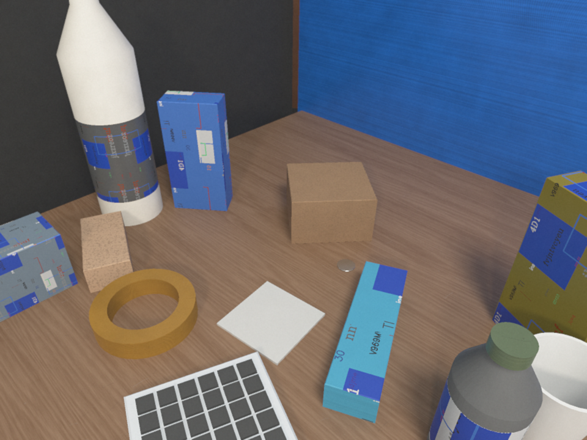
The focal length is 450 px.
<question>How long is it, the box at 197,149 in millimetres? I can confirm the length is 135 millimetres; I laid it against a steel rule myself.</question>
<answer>135 mm</answer>
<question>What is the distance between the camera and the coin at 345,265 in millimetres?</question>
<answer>451 mm</answer>
